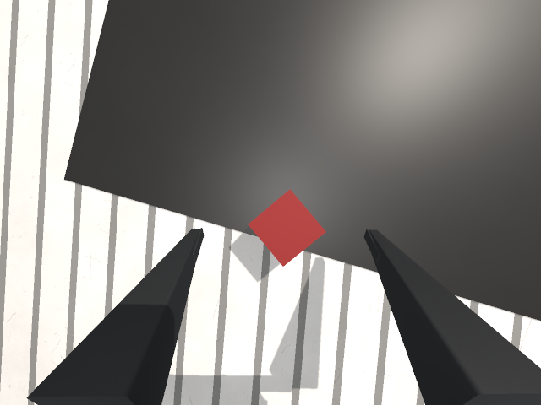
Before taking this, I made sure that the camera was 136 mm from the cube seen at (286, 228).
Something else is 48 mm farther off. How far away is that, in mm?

184 mm

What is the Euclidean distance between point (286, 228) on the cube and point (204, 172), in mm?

About 73 mm

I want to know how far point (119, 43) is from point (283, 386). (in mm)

About 266 mm

